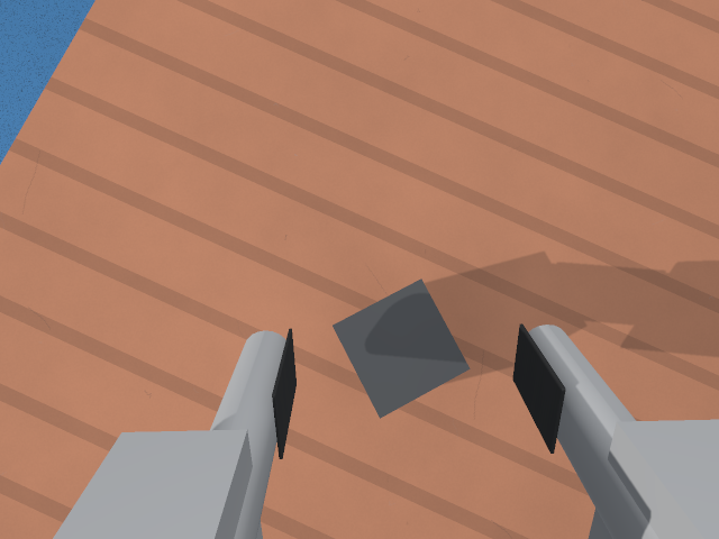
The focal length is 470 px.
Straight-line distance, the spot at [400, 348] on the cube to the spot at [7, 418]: 16 cm.
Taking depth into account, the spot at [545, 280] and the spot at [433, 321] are 6.8 cm apart.
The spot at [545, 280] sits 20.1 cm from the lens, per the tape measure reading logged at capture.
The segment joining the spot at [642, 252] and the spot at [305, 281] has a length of 14.7 cm.
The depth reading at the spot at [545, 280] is 20.1 cm.
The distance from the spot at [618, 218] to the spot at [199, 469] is 19.8 cm.
